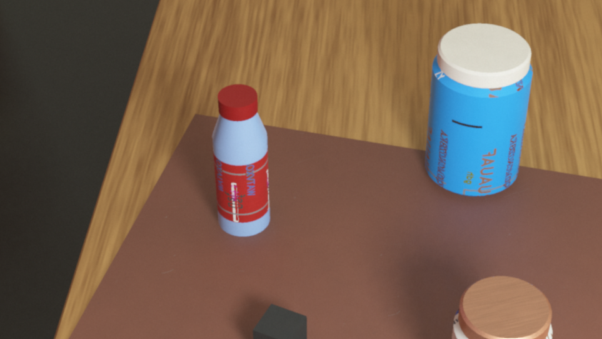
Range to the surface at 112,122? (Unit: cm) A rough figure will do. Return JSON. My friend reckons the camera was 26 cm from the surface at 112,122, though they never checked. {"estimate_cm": 206}
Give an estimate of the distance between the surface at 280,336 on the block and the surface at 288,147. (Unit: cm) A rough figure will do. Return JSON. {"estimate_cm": 25}
